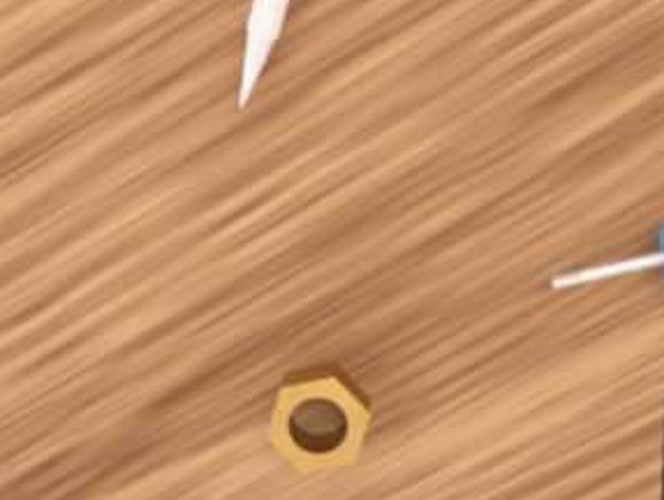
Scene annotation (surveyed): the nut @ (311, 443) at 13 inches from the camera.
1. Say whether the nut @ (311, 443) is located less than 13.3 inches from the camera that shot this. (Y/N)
Y
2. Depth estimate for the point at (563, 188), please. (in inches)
Seen from the camera, the point at (563, 188) lies at a depth of 12.5 inches.
